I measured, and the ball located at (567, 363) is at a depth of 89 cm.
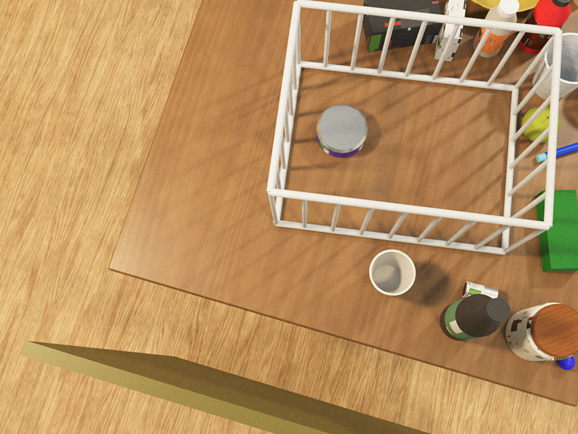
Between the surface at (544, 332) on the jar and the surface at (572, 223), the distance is 18 cm.
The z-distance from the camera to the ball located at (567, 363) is 89 cm.
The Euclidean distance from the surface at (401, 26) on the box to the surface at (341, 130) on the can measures 17 cm.
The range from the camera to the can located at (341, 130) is 96 cm.
